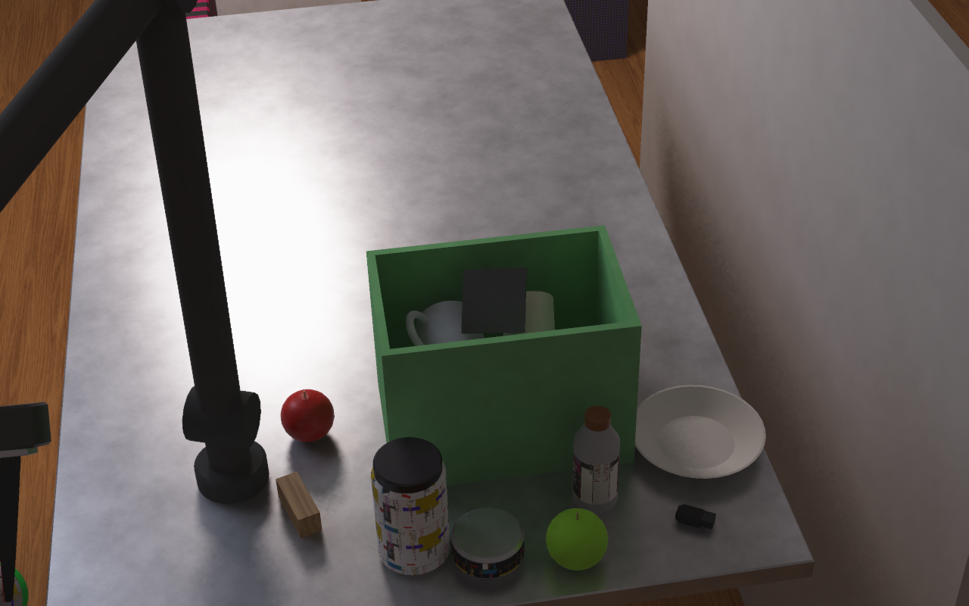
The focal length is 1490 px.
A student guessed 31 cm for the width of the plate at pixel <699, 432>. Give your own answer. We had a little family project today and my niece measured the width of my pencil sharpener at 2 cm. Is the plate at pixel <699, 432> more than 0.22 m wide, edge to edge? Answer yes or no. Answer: no
